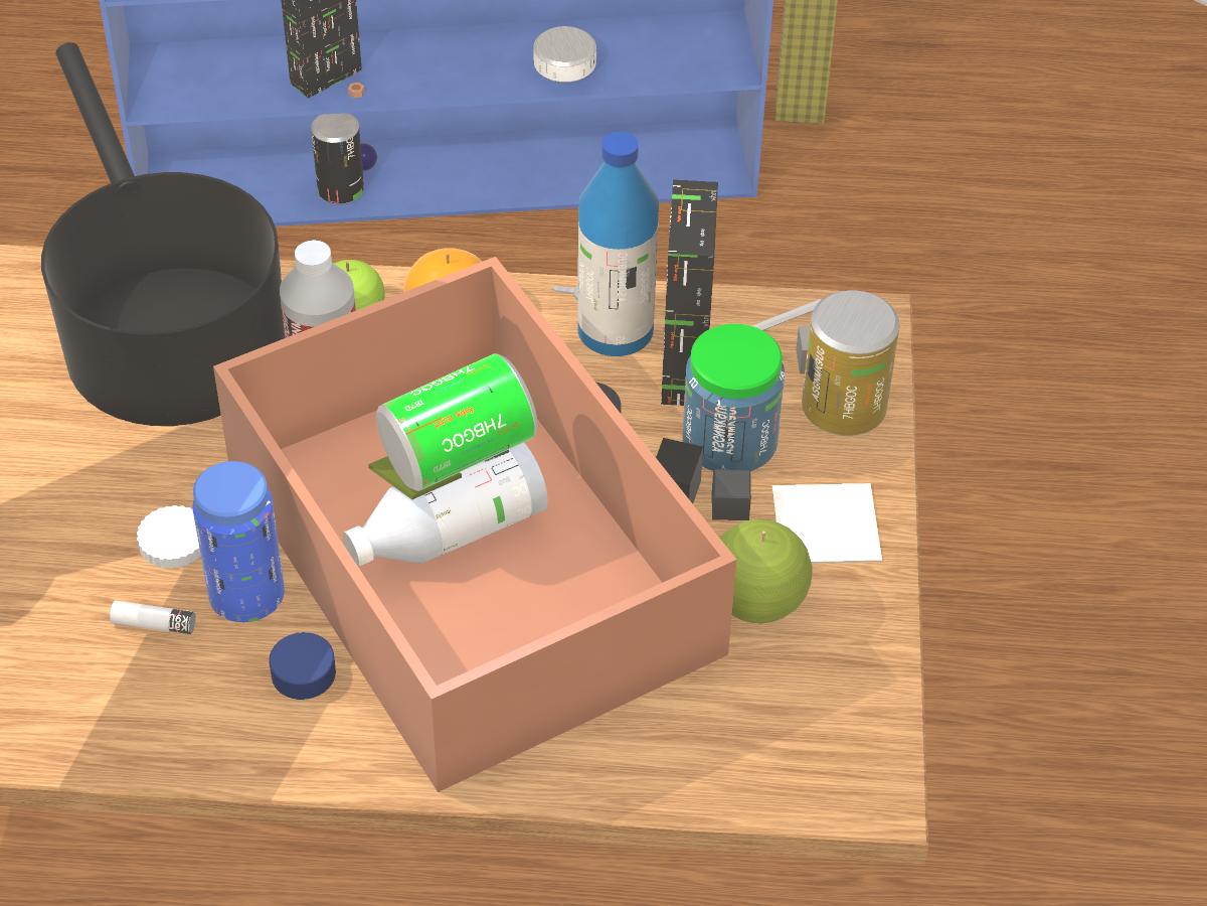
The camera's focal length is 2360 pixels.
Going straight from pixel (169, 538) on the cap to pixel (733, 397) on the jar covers 1.6ft.
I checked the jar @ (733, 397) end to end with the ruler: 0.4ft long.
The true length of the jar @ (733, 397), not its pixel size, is 0.4ft.
